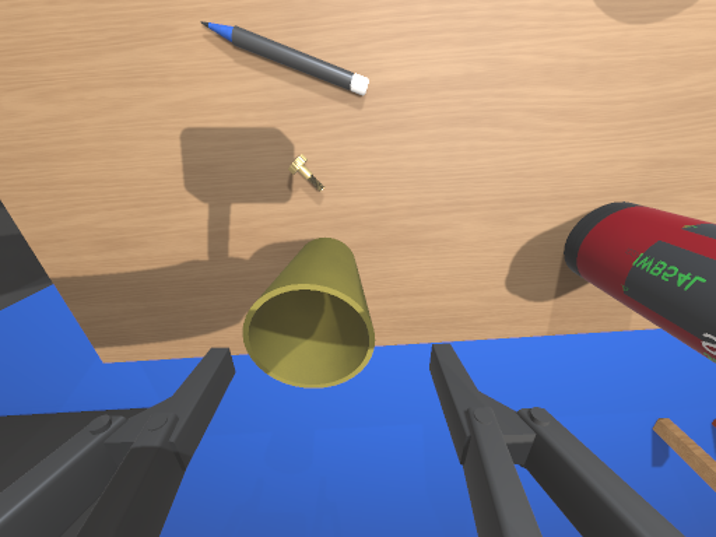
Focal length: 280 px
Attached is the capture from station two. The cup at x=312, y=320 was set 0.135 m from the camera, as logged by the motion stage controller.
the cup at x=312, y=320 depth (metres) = 0.135
